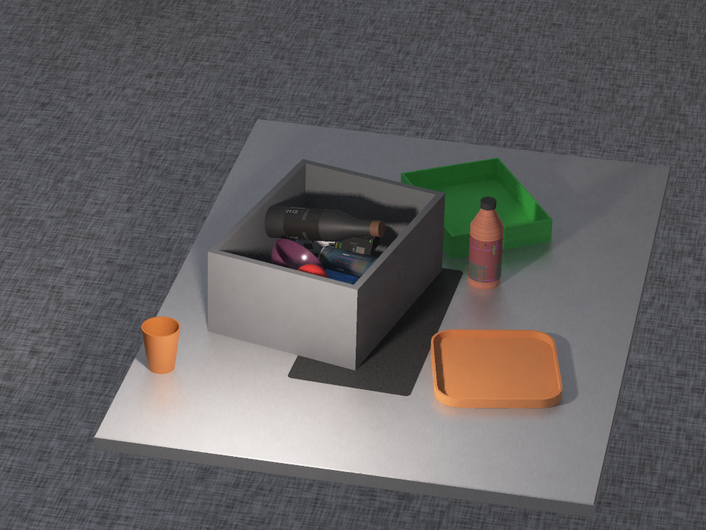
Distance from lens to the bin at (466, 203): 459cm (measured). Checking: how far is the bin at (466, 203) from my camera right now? 459cm.
